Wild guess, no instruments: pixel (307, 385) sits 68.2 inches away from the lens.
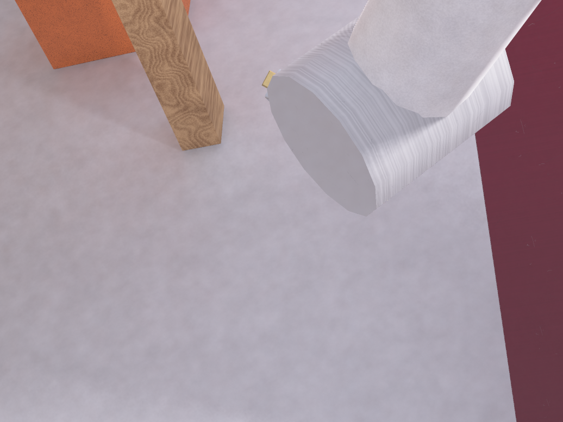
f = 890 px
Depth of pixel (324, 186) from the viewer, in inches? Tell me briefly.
Looks like 16.7 inches.
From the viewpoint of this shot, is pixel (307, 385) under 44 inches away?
No
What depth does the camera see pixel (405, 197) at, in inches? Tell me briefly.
I'd say 76 inches.
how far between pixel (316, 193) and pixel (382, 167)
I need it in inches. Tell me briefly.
64.5 inches
